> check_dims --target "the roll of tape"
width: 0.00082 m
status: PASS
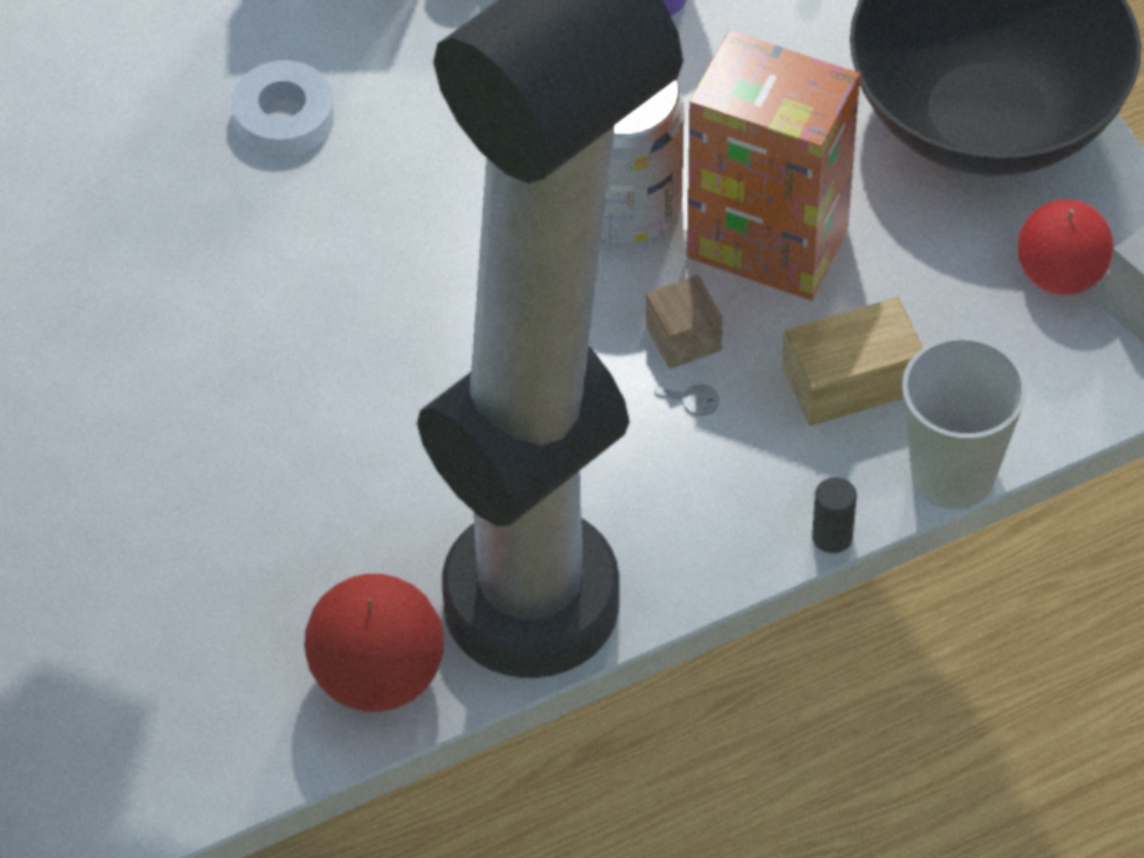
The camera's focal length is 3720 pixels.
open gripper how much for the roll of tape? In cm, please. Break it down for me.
0.00082 m can't be right, so I'll go by the picture.
Depth ≈ 246.8 cm
Edges: (233, 115), (332, 101)
Span in pixels = √((332 - 233)² + (115 - 101)²) = 100 px
Physical span = depth · span in pixels / focal length = 246.8 · 100 / 3720 = 6.6 cm
